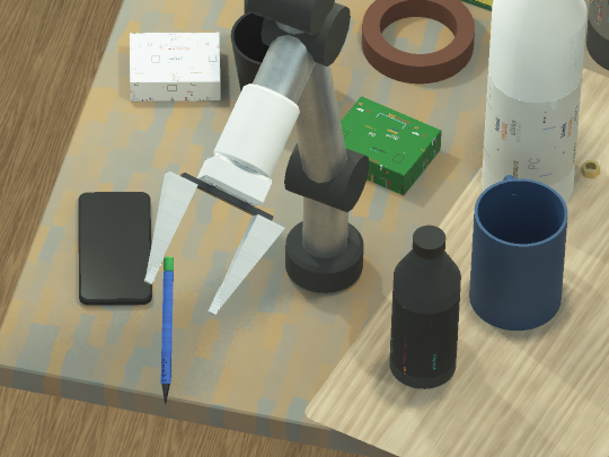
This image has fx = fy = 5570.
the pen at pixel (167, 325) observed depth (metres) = 4.87
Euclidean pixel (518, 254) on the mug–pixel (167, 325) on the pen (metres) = 0.41
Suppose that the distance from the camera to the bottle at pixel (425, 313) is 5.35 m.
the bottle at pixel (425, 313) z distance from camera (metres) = 5.35
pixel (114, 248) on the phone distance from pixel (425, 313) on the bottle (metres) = 0.36
